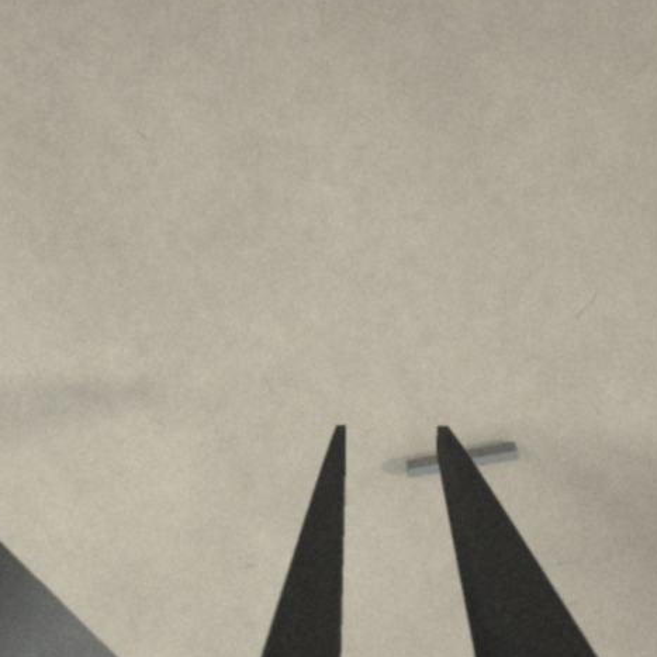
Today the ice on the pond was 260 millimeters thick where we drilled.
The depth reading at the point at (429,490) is 234 millimeters.
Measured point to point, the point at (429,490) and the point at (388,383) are 51 millimeters apart.
